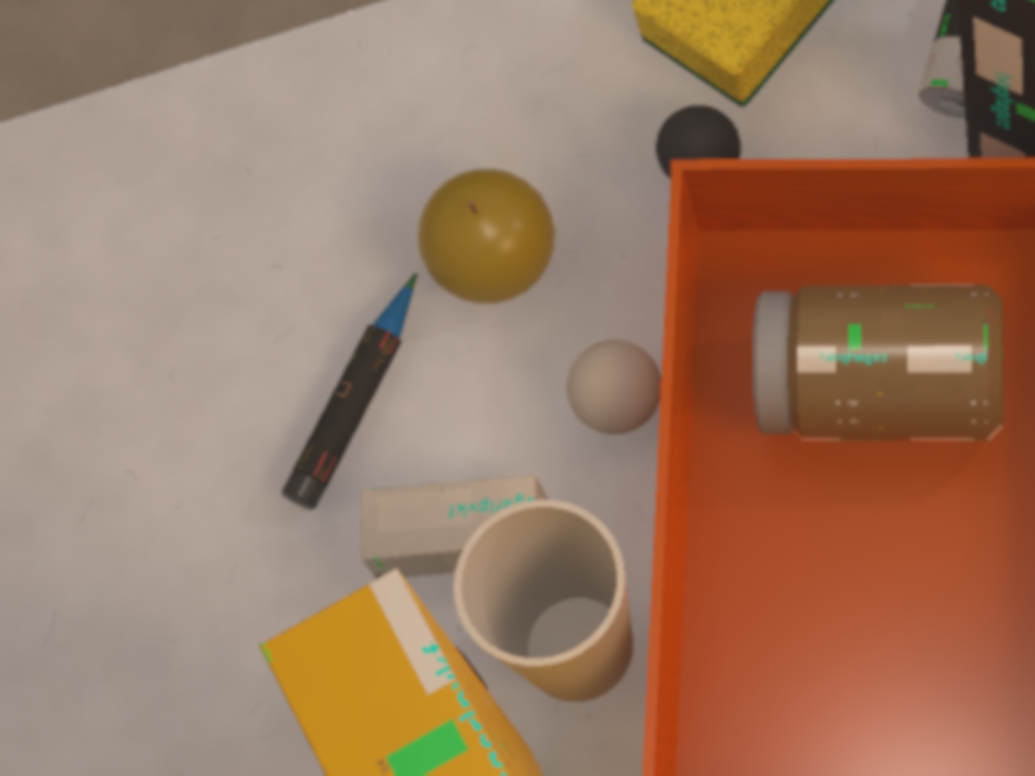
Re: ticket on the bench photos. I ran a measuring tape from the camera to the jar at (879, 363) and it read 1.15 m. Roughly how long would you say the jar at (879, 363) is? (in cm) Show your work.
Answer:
Distance = 115.0 cm (given)
Edge pixels: (753, 362), (1002, 362)
Apparent size = 1002 - 753 = 249 px
Focal length ≈ 3010 px
True size = distance × apparent size / focal length = 115.0 × 249 / 3010 = 9.5 cm
